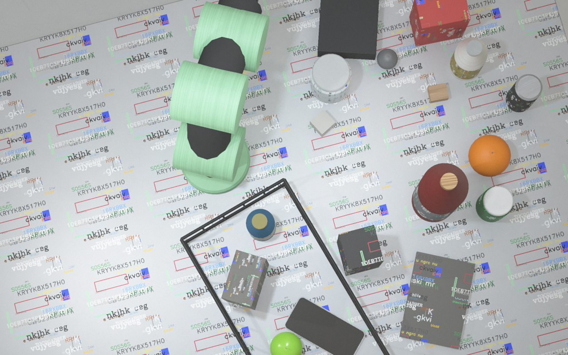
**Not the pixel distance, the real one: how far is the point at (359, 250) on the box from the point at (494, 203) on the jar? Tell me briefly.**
It comes to 1 foot.

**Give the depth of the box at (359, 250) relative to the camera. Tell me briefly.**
8.1 feet or so.

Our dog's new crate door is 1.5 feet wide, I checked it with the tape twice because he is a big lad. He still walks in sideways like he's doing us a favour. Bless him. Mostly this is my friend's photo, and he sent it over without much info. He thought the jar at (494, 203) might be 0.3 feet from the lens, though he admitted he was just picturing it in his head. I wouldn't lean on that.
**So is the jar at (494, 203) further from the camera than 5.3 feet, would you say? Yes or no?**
Yes.

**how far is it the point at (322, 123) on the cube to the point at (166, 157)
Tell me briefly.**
It's about 1.1 feet.

